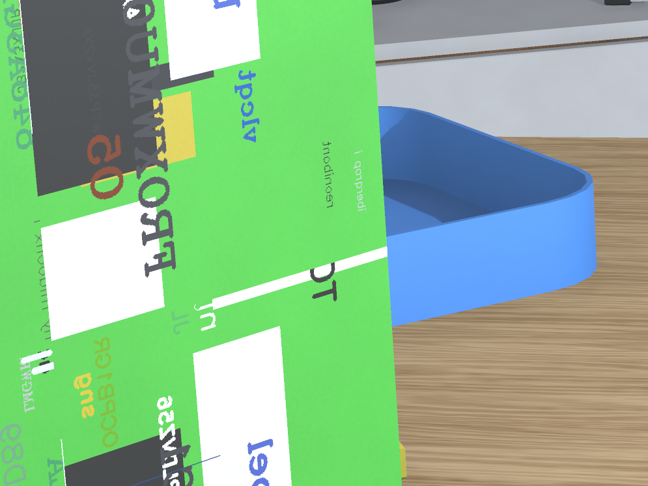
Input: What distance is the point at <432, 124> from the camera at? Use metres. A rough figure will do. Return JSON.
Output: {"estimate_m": 1.36}
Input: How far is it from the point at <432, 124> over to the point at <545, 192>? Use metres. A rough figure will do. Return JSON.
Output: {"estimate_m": 0.1}
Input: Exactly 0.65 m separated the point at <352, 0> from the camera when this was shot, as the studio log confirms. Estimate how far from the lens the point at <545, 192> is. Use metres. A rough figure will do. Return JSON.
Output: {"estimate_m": 1.27}
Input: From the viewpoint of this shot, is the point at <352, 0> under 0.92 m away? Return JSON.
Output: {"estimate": true}
